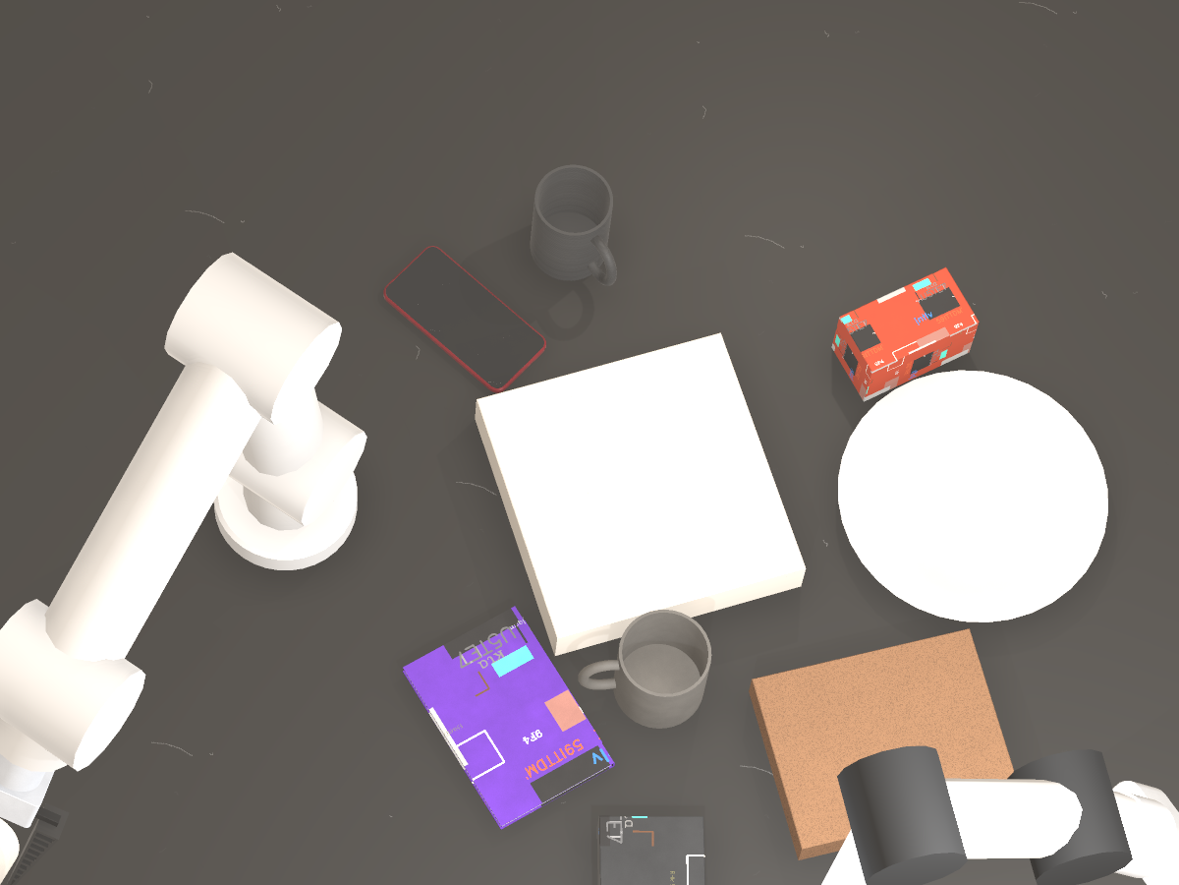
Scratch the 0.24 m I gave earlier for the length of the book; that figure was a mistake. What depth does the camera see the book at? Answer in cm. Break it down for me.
Real size ~ 18.3 cm
Edges: (459, 637), (558, 797)
Apparent size = sqrt((558 - 459)**2 + (797 - 637)**2) = 188 px
Focal length ~ 4560 px
Depth = focal length * real size / apparent size = 4560 * 18.3 / 188 = 443.9 cm
